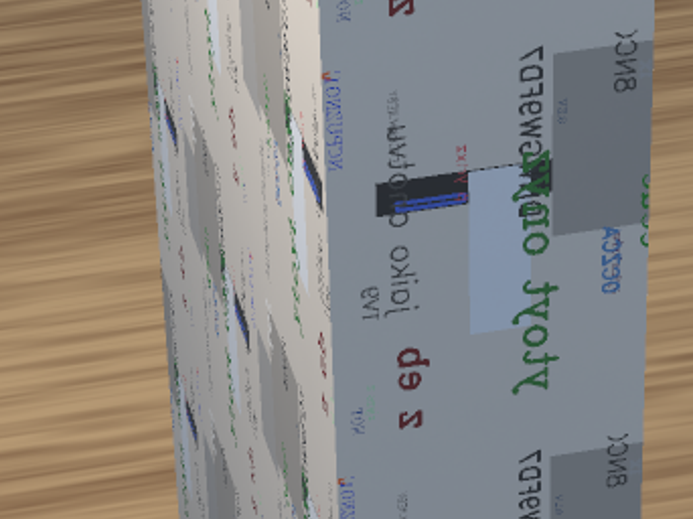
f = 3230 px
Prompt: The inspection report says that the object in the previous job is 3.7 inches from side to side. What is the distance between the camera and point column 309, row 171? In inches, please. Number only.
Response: 20.7

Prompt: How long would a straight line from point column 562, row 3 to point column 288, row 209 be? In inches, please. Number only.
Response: 2.8

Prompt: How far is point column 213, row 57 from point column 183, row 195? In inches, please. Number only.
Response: 3.2

